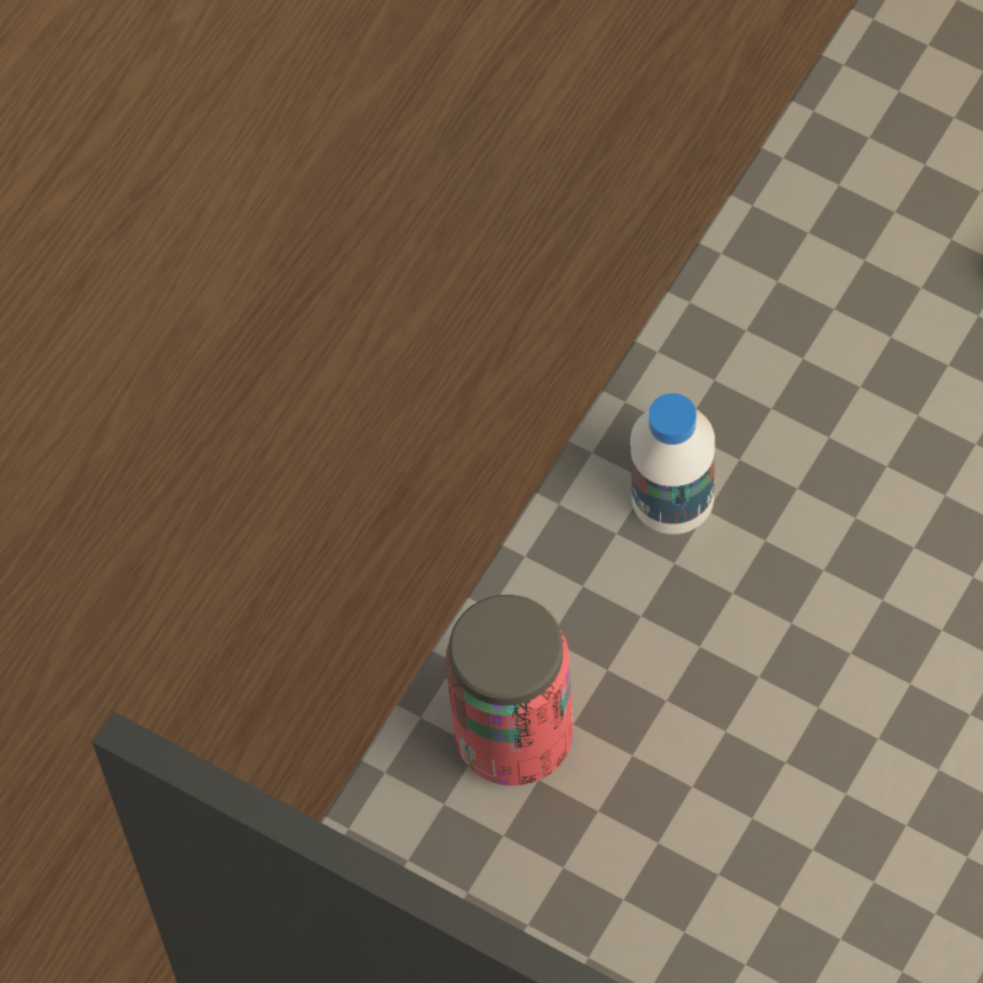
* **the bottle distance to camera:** 244 centimeters
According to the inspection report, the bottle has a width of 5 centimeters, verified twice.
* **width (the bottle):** 5 centimeters
